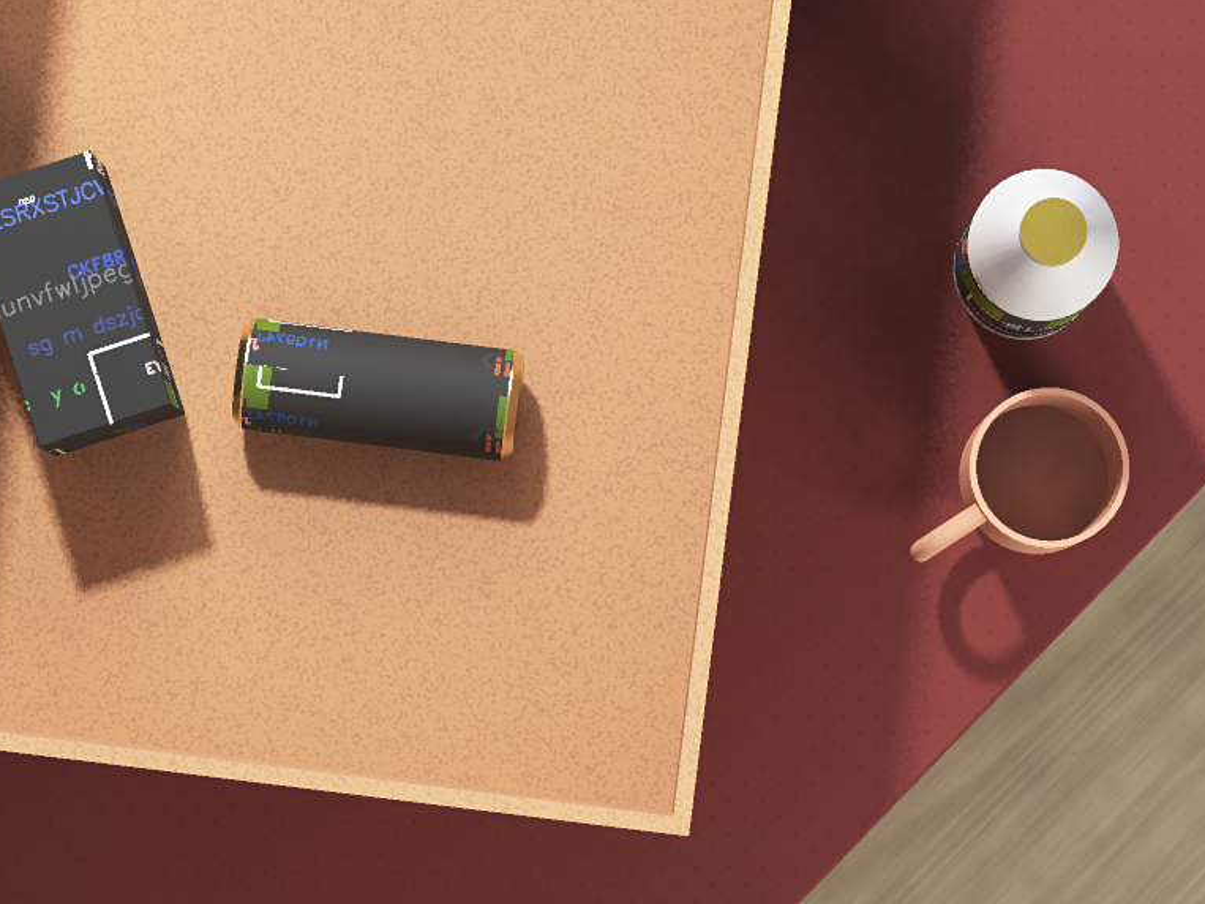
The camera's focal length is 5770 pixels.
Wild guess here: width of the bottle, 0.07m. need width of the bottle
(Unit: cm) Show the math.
Distance from the camera: about 262.0 cm
Edge pixels: (982, 202), (1086, 306)
Apparent size = sqrt((1086 - 982)^2 + (306 - 202)^2) = 147 px
Real size = distance from the camera * apparent size / focal length = 262.0 * 147 / 5770 = 6.7 cm
